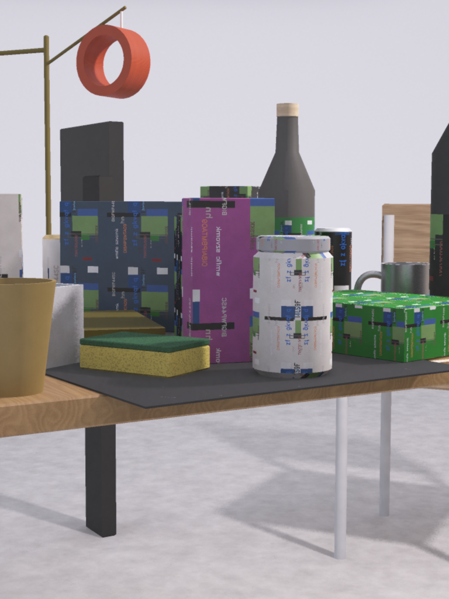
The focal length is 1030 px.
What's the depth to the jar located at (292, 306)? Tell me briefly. About 96.6 cm from the camera.
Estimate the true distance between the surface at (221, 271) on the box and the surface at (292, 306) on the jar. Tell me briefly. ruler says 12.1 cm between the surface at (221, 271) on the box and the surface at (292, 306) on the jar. No need to estimate: it's 12.1 cm.
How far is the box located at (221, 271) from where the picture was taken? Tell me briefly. Depth: 106.2 cm.
